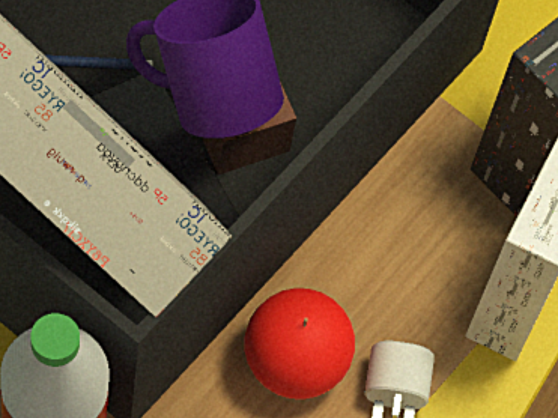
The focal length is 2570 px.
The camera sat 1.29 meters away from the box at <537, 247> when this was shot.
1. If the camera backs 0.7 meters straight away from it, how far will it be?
1.99 meters.
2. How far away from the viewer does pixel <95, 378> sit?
Roughly 1.25 meters.
